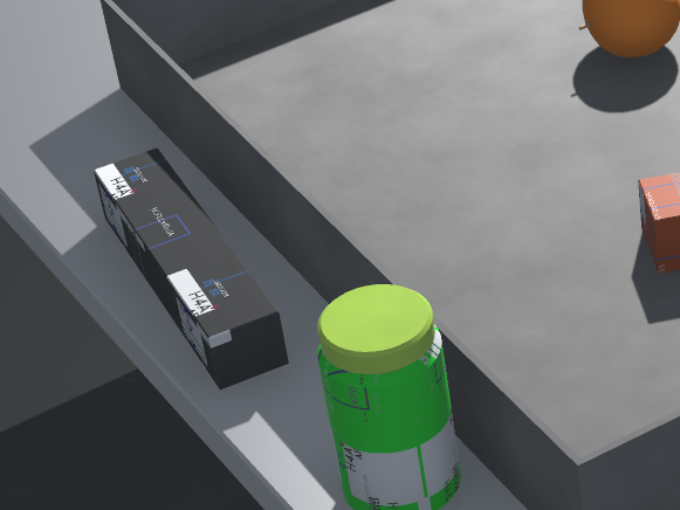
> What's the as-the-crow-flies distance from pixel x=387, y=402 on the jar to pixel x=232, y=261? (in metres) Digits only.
0.23
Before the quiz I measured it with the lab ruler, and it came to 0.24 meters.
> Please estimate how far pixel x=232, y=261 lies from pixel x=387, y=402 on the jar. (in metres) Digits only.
0.24
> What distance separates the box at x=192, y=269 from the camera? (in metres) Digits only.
1.47
